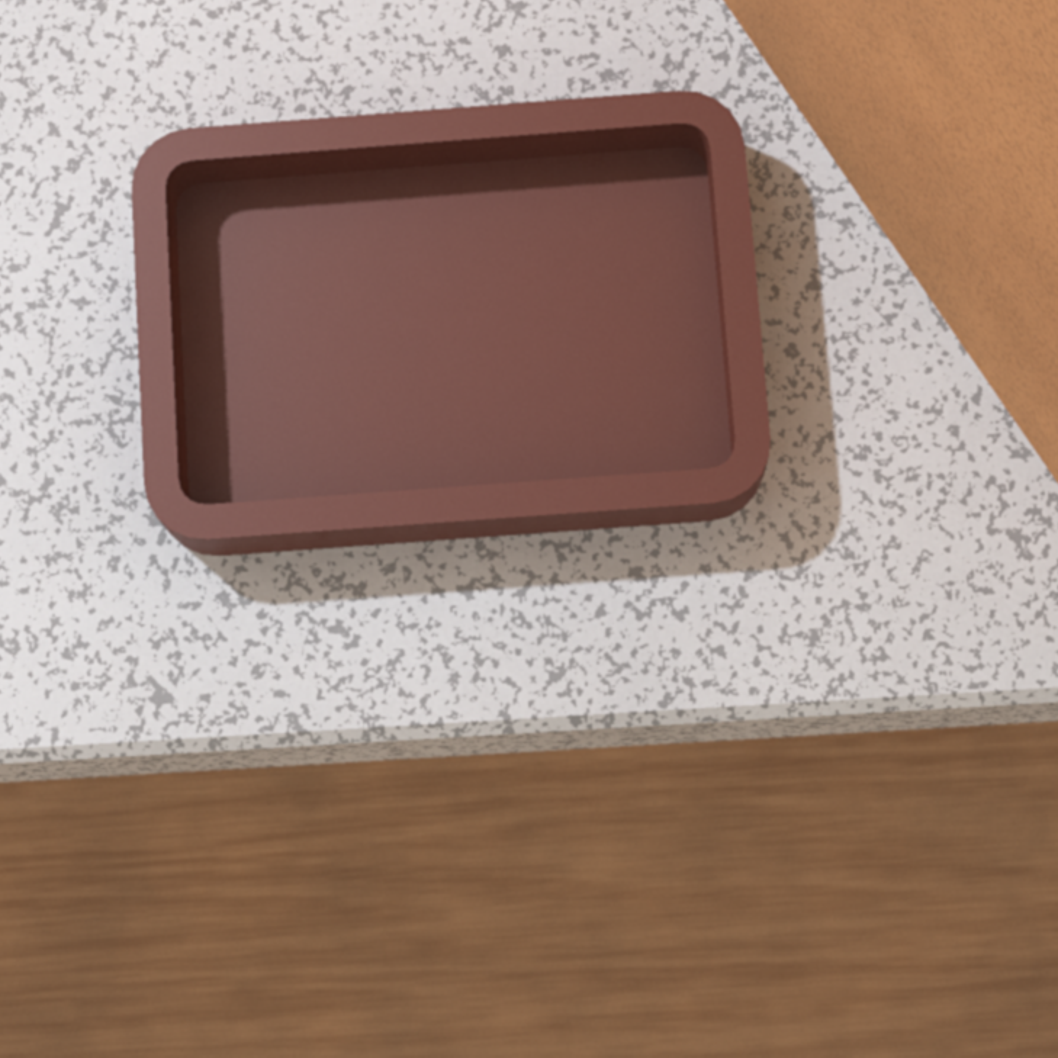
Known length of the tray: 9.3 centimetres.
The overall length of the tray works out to 9.3 centimetres.
